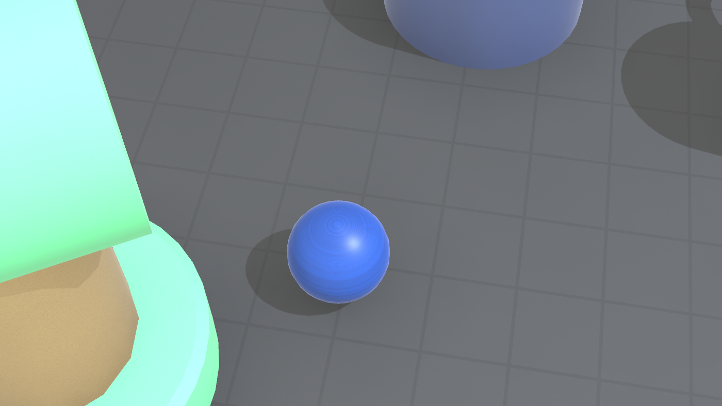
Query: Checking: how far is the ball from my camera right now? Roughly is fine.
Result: roughly 36cm
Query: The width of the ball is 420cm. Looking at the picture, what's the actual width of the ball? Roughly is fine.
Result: It looks closer to 4cm, so I'd double-check that 420cm.
